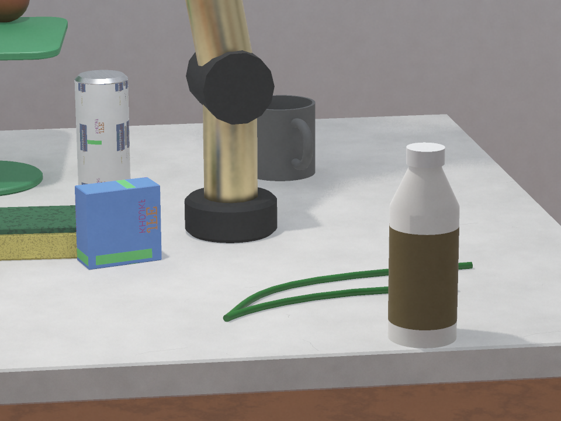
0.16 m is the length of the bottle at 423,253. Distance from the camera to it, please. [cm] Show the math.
True size = 16.0 cm, as given
Opposite edges: (421, 348), (425, 143)
Apparent size = √((425 − 421)² + (348 − 143)²) = 205 px
Focal length ≈ 1830 px
Distance from the camera = focal length × true size ÷ apparent size = 1830 × 16.0 ÷ 205 = 142.8 cm
